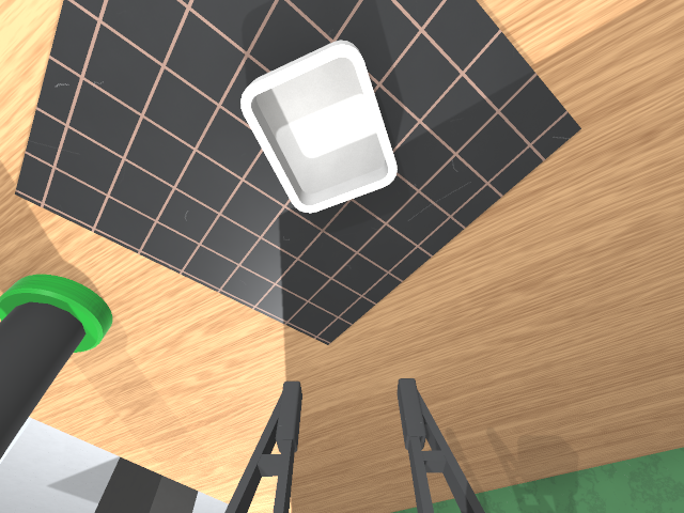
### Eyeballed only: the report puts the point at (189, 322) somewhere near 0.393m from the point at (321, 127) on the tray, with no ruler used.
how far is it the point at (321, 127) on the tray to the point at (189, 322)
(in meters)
0.247

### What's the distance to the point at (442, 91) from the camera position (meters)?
0.23

